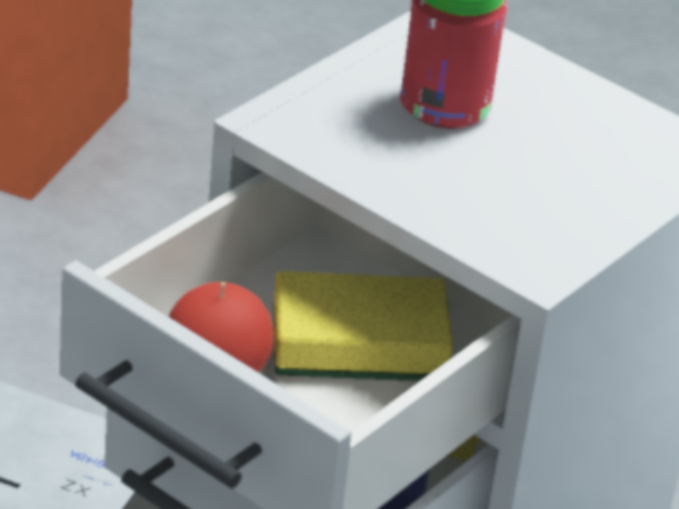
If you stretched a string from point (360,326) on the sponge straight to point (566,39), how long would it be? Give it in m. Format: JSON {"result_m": 3.04}
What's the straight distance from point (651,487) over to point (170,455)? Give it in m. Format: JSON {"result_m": 0.38}
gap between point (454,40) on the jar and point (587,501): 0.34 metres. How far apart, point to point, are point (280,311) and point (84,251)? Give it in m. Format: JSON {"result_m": 2.36}
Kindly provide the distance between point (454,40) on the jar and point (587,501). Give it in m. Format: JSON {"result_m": 0.34}
